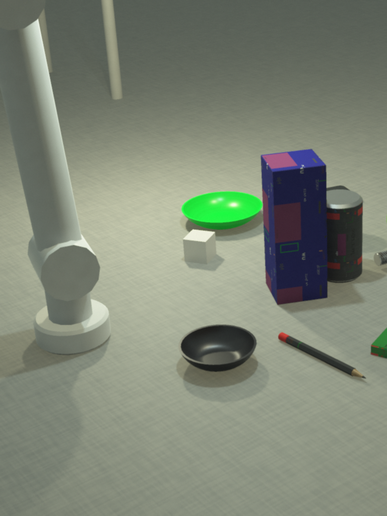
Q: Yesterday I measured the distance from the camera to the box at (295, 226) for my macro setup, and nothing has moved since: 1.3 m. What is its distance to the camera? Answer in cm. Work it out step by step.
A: Depth: about 130.0 cm (as stated)
No estimate is needed, so the answer is 130.0 cm.
